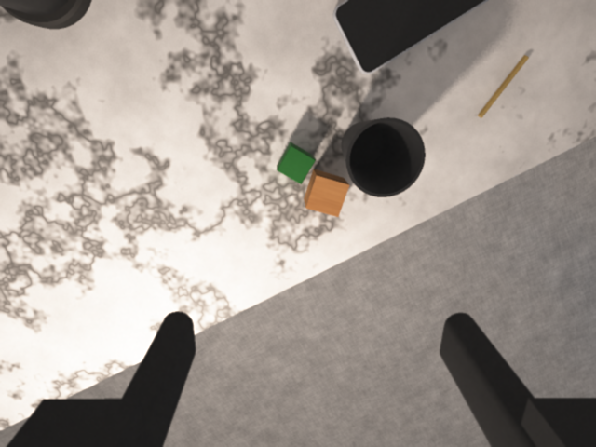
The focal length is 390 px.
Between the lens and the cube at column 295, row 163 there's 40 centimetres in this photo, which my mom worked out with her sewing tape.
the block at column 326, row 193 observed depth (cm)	41
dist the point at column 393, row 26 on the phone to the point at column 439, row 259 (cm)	93
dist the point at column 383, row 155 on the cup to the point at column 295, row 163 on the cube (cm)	10
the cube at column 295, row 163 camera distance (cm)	40
